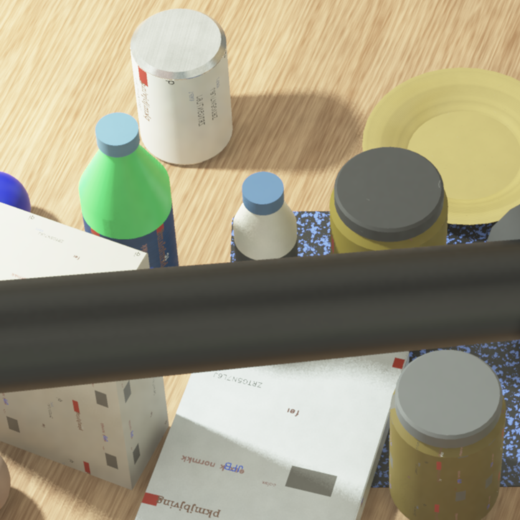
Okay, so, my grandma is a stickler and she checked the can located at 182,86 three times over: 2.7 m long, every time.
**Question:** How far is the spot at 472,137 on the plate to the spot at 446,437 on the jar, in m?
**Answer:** 0.38 m.

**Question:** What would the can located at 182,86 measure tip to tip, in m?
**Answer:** About 0.13 m, going by the photo. Is 2.7 m a typo?

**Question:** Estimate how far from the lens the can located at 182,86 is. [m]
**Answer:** 1.76 m.

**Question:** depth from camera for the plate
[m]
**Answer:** 1.85 m.

